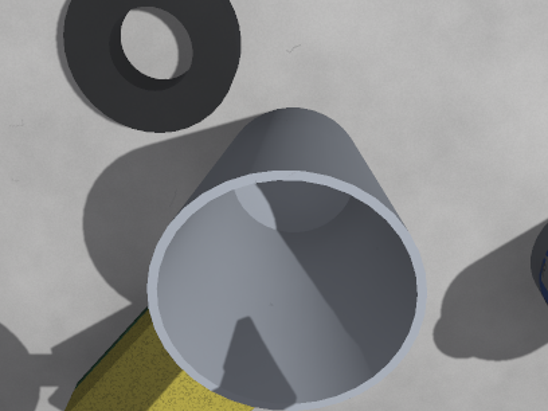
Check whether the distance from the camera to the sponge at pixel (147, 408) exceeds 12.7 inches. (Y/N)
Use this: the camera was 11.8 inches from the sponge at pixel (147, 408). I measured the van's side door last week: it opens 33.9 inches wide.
N.
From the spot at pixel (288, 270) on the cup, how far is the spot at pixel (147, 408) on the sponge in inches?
In the real scene, the spot at pixel (288, 270) on the cup and the spot at pixel (147, 408) on the sponge are separated by 3.6 inches, point to point.
